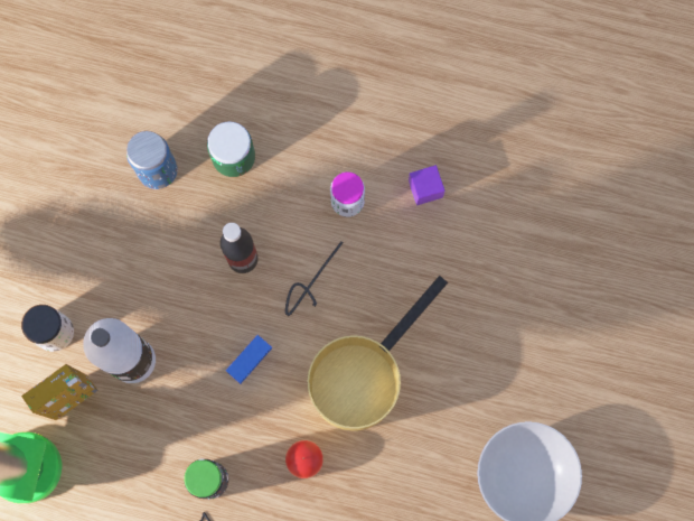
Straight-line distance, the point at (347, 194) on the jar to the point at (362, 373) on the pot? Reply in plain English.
They're about 0.34 m apart.

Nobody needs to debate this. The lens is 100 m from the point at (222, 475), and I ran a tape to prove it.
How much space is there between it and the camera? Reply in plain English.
100 m can't be right. It looks like about 2.13 m.

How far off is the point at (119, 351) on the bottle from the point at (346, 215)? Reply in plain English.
0.55 m or so.

